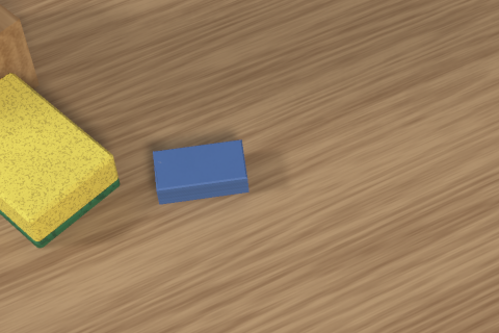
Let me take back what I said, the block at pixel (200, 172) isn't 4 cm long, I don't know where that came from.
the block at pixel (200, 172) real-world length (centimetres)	5
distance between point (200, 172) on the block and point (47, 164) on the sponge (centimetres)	8
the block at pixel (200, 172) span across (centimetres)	3
